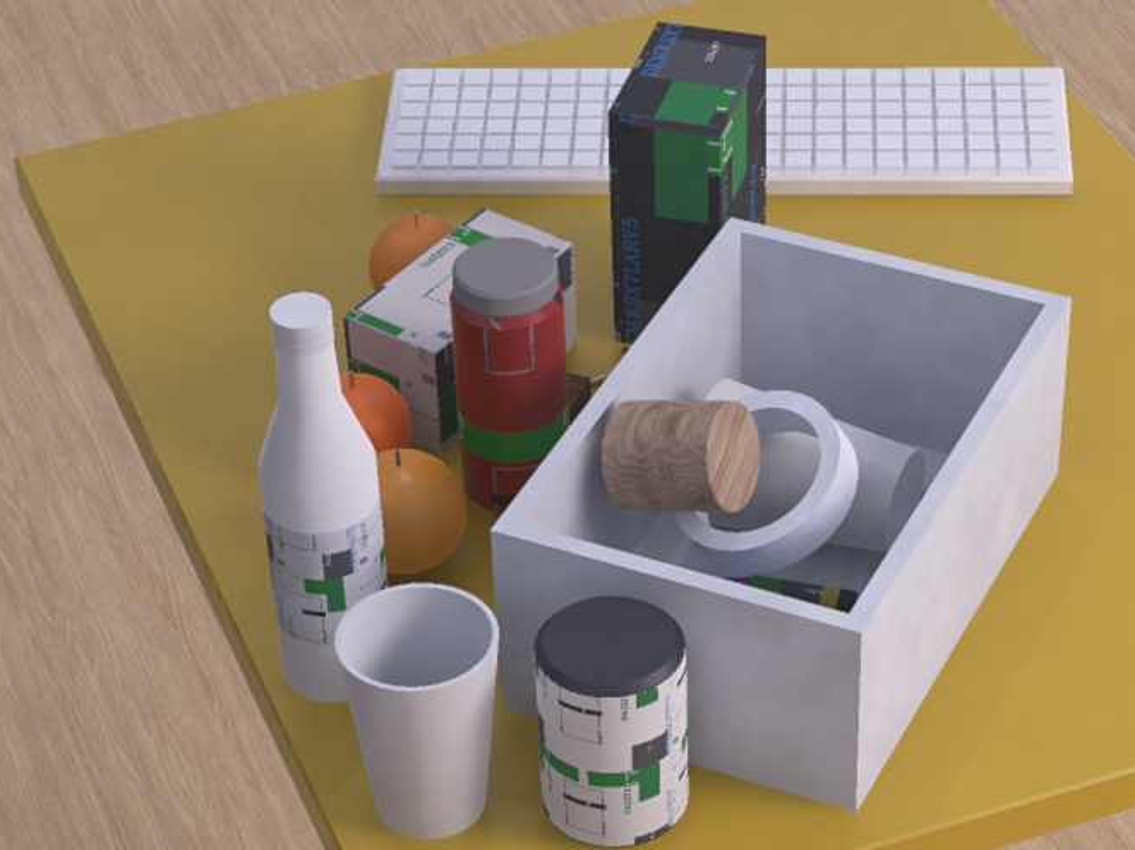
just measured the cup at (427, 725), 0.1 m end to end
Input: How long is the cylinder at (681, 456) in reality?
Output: 0.06 m end to end.
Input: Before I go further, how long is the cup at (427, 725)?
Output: 0.1 m end to end.
